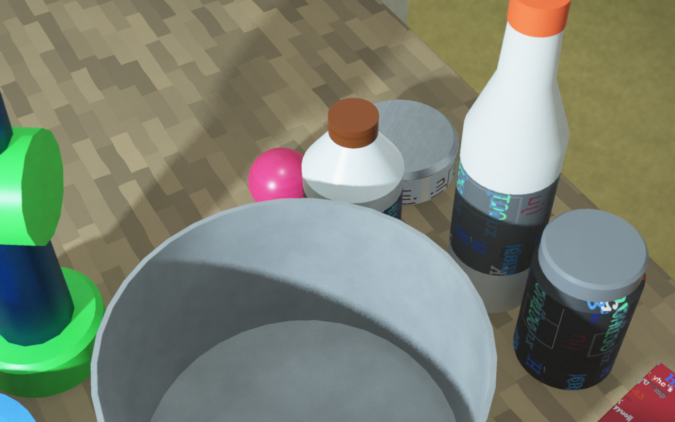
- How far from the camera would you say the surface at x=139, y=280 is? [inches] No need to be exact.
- Around 20 inches.
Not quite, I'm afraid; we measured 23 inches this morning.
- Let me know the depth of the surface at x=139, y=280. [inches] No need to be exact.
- 23 inches.
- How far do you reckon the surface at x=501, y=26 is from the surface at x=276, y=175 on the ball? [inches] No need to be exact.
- Around 74 inches.
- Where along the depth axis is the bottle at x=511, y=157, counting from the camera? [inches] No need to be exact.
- Around 24 inches.
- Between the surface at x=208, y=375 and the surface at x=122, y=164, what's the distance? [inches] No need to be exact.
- Around 10 inches.
